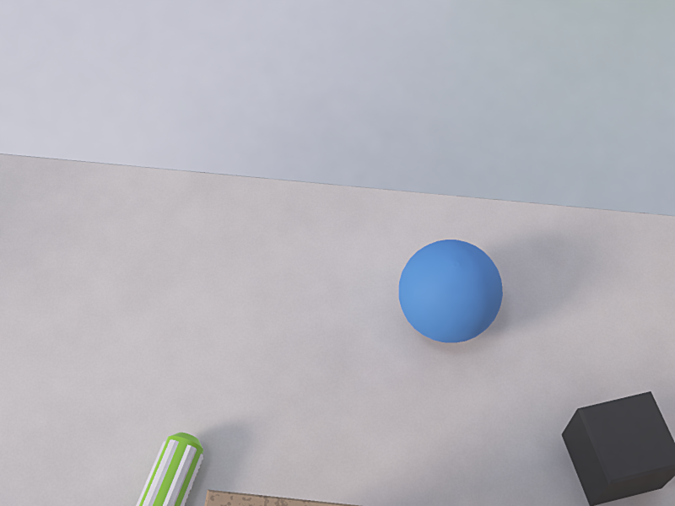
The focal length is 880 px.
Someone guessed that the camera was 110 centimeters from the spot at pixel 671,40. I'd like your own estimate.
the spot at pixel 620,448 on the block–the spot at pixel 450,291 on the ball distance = 8 centimeters
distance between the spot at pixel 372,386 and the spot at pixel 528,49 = 118 centimeters
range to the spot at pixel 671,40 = 144 centimeters
